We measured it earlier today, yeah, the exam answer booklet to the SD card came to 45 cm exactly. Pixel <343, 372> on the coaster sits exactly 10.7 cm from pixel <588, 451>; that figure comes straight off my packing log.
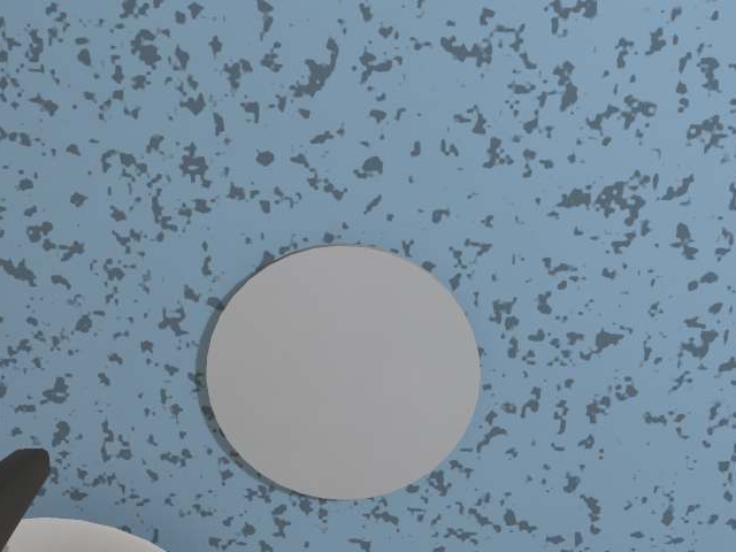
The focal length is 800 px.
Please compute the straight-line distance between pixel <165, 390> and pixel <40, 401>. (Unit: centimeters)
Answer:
5.2 cm
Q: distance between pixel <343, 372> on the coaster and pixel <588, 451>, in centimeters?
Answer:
10.7 cm
